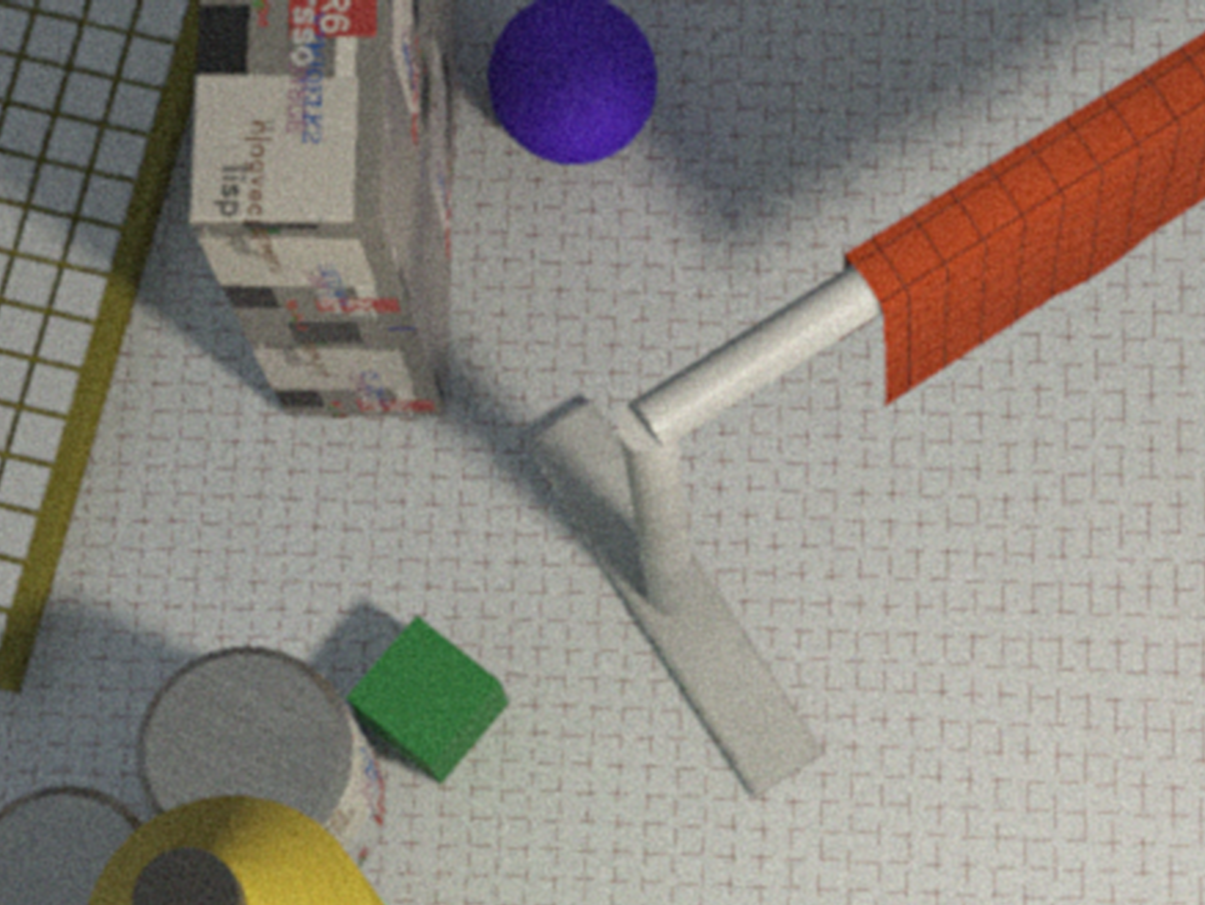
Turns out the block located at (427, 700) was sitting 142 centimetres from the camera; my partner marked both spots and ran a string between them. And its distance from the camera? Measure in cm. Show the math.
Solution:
Distance from the camera = 142.0 cm (your figure)
There's nothing to calculate: the depth is 142.0 cm.
